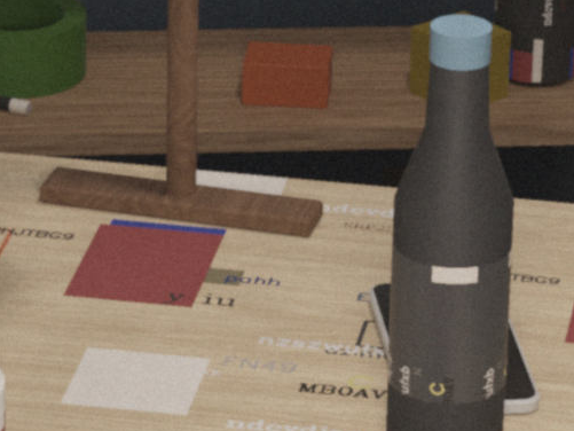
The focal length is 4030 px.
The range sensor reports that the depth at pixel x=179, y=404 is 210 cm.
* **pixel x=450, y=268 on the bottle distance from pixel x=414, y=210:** 3 cm
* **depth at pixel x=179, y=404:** 210 cm
